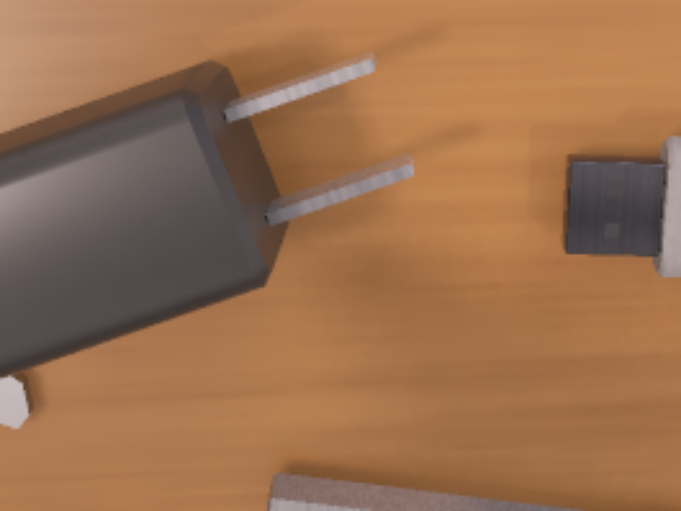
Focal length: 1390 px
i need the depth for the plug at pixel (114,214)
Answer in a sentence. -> The depth is 151 millimetres.
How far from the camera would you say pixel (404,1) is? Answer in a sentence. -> Pixel (404,1) sits about 170 millimetres away.
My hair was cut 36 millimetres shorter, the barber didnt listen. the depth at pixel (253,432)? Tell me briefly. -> Around 187 millimetres.
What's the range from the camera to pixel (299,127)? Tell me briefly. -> Around 175 millimetres.
